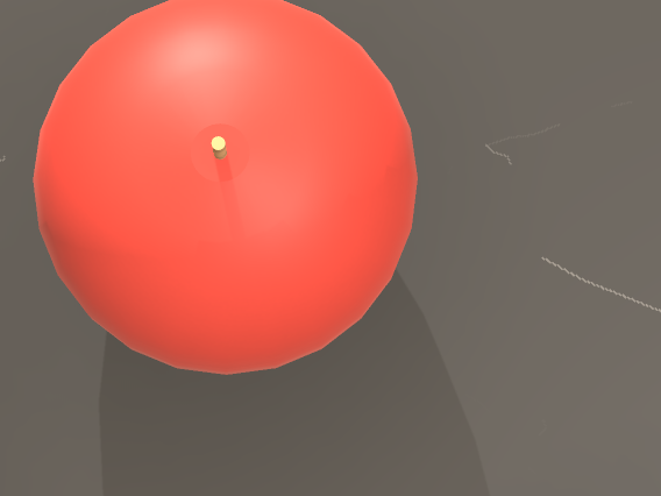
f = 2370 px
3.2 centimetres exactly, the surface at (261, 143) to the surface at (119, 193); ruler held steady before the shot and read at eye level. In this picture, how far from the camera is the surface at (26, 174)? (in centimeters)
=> ~57.5 centimetres
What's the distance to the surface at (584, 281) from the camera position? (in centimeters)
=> ~57.4 centimetres
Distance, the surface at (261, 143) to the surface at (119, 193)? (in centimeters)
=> 3.2 centimetres
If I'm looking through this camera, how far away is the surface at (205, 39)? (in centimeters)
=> ~50.6 centimetres
